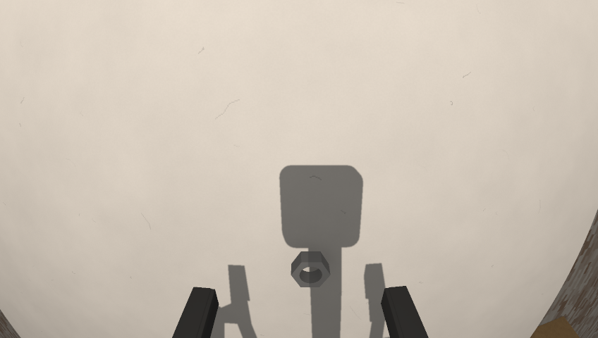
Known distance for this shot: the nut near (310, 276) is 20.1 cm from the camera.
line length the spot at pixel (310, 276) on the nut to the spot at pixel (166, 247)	10.5 cm
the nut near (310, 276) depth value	20.1 cm
